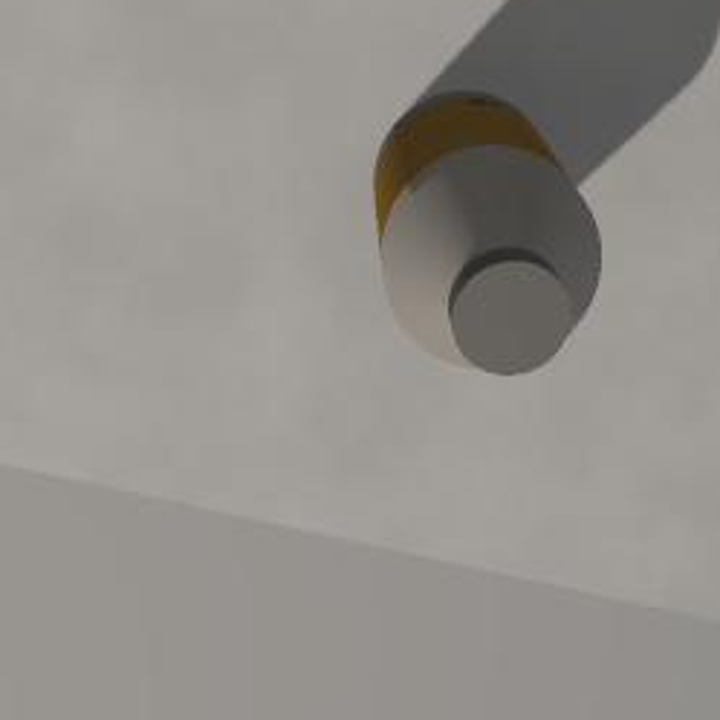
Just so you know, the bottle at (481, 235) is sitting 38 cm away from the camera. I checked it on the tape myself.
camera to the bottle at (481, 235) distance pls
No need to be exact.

38 cm

